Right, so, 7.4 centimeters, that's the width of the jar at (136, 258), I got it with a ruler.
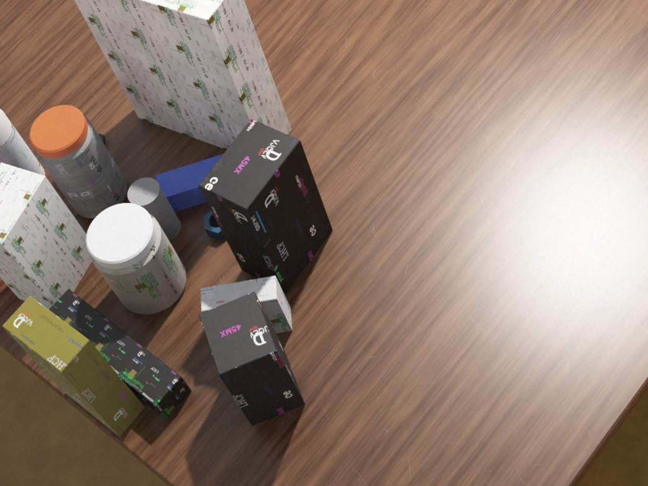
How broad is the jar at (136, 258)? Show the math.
Actual size: about 7.4 cm (from the question)
Answer: 7.4 cm
